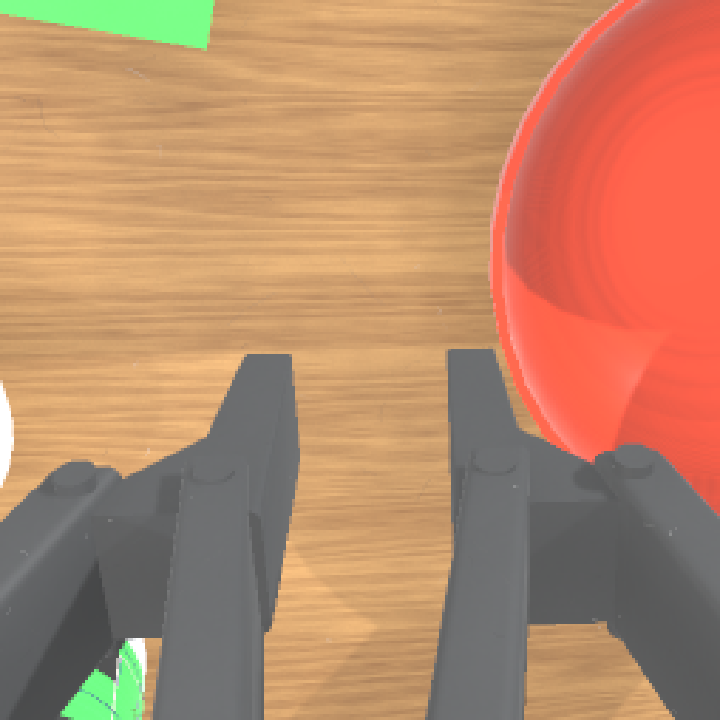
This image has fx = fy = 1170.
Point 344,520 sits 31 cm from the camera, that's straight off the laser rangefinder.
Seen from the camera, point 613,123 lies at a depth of 28.1 cm.
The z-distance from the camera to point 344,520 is 31 cm.
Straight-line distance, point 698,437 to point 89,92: 17.2 cm.
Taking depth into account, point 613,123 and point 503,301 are 6.2 cm apart.
